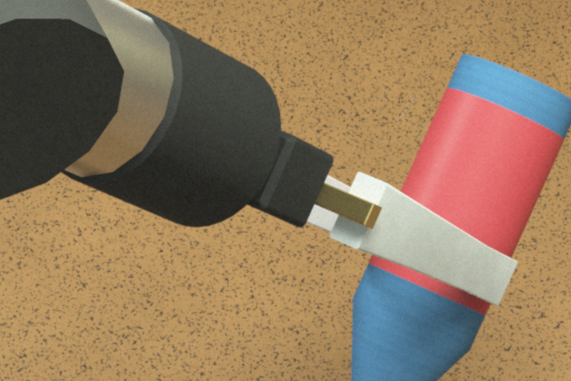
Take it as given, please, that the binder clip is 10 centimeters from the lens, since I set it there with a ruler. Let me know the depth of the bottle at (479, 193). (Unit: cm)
Relative to the camera, the bottle at (479, 193) sits at a depth of 86.7 centimeters.
